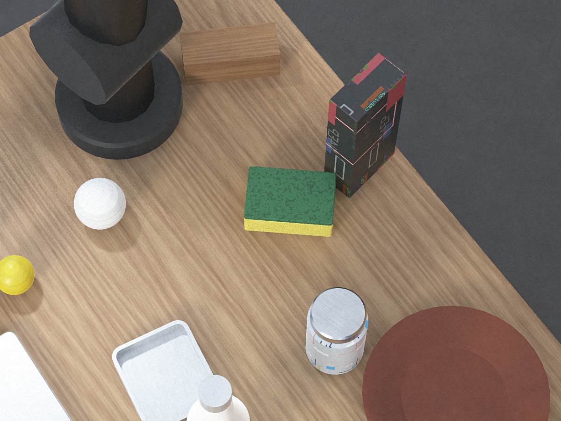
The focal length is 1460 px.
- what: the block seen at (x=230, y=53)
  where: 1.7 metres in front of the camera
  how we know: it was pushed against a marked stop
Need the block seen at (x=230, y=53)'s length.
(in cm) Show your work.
Distance from the camera ≈ 170.0 cm (from the question)
Edges: (183, 58), (278, 48)
Apparent size = √((278 − 183)² + (58 − 48)²) = 96 px
Physical size = distance from the camera × apparent size / focal length = 170.0 × 96 / 1460 = 11.2 cm
